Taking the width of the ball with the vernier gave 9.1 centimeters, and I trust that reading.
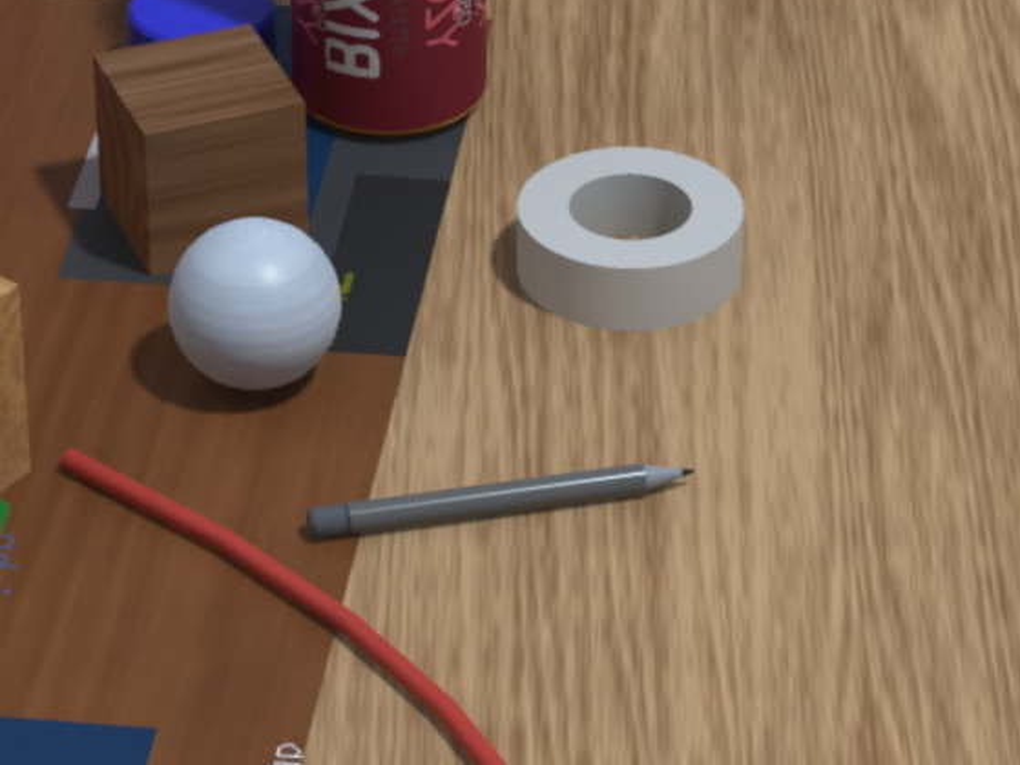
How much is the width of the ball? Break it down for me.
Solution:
True size ≈ 9.1 cm (your figure)
No estimate is needed, so the answer is 9.1 cm.
